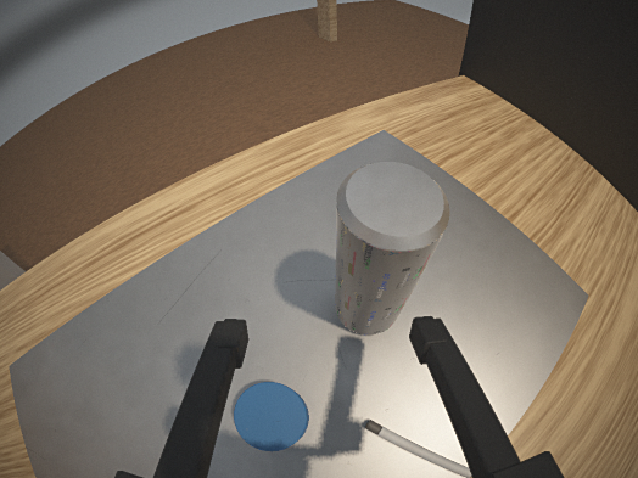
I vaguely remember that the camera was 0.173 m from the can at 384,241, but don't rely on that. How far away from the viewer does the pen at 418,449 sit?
0.166 m.
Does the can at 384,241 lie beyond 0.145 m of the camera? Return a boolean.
False
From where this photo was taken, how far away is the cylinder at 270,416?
0.174 m.
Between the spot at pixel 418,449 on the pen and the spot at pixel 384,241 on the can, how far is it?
0.161 m.
